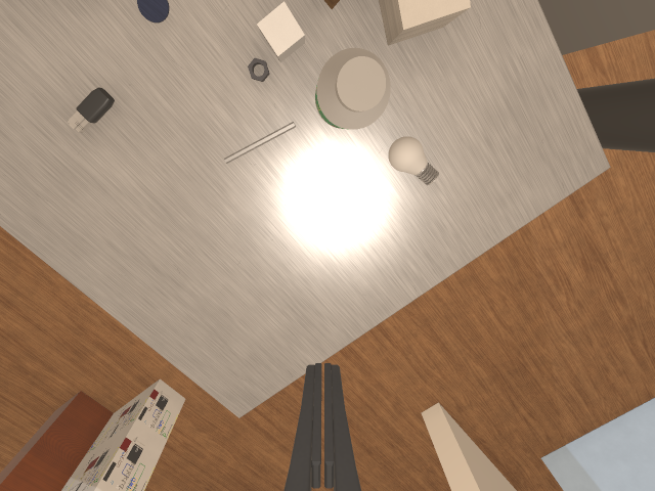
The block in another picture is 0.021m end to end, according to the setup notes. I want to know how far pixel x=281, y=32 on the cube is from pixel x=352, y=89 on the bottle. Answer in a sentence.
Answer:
A straight line from pixel x=281, y=32 on the cube to pixel x=352, y=89 on the bottle would be 0.108m long.
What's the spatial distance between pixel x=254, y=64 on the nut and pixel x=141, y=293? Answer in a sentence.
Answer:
The direct distance between pixel x=254, y=64 on the nut and pixel x=141, y=293 works out to 0.264m.
